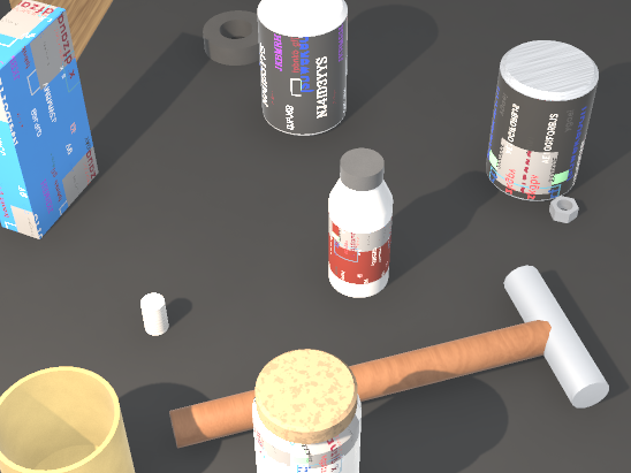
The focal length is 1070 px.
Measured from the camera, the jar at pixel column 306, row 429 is 57 centimeters away.
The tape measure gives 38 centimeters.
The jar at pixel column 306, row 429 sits 38 centimeters from the camera.
